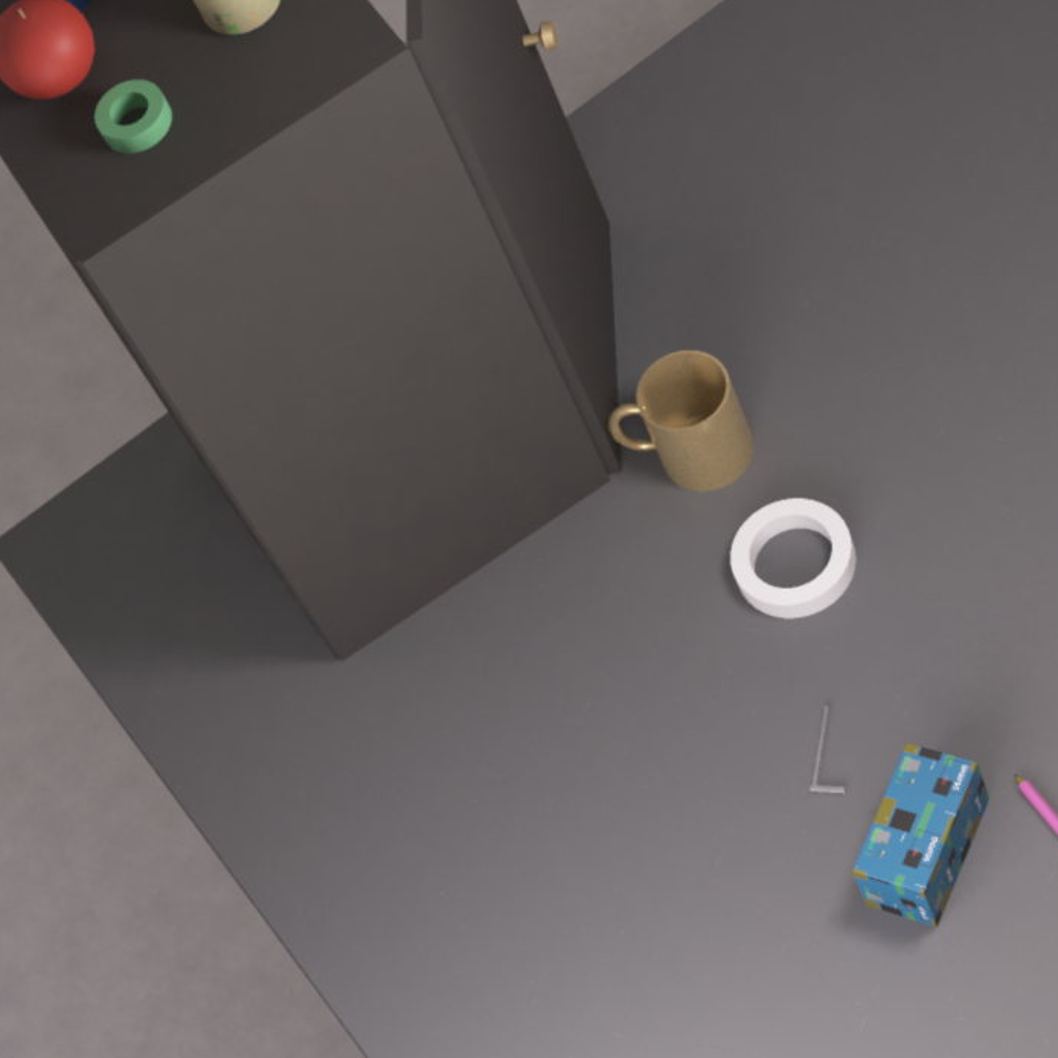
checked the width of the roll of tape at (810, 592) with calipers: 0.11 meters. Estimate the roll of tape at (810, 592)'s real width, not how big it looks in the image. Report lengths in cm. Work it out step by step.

True span = 11.0 cm, as given
There's nothing to calculate: the width is 11.0 cm.
